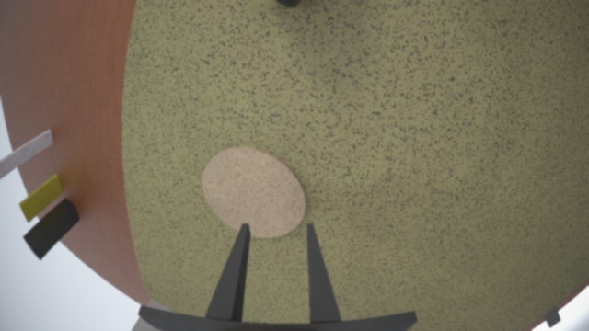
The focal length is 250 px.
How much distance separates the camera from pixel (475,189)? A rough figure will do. ~0.16m
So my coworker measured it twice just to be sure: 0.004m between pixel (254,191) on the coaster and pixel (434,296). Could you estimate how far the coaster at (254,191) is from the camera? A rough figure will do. ~0.2m
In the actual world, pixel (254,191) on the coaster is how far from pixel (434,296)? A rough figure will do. About 0.25m, going by the photo. Is 0.004m a typo?
